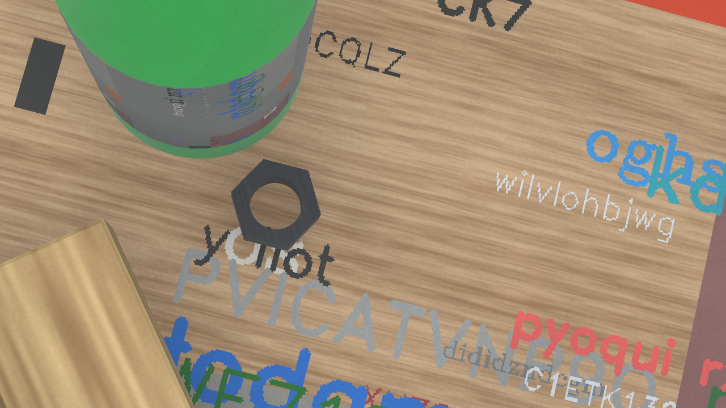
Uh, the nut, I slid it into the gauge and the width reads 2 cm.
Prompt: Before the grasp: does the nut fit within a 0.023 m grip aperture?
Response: yes

